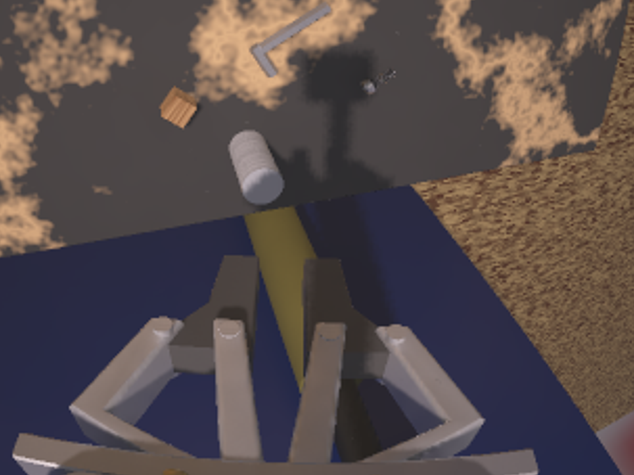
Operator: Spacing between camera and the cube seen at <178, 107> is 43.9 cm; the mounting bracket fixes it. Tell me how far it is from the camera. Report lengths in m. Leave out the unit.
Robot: 0.439
